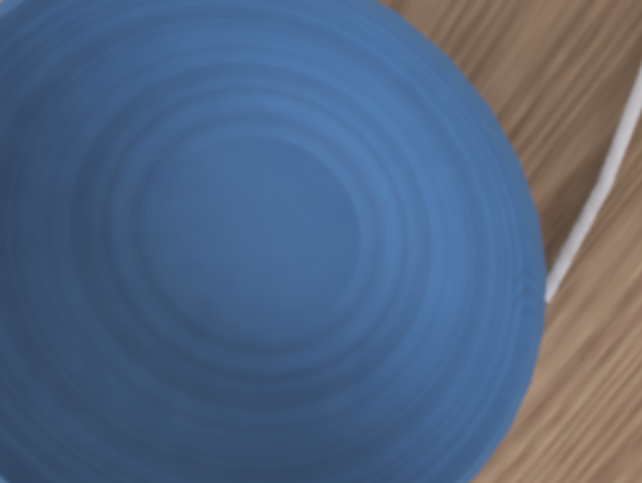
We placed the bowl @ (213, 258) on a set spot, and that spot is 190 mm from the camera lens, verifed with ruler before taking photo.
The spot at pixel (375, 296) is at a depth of 185 mm.
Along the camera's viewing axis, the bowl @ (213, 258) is 190 mm out.
